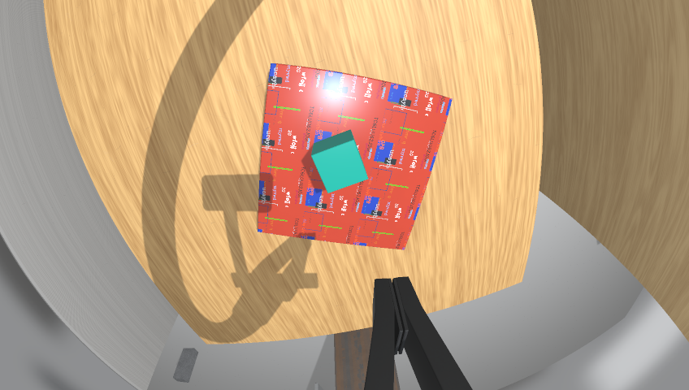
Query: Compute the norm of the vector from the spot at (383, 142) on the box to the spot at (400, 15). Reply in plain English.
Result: Roughly 0.133 m.
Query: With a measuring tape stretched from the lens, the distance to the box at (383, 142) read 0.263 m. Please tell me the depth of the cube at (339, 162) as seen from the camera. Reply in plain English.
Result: Depth: 0.23 m.
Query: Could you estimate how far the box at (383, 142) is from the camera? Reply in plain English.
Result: 0.263 m from the camera.
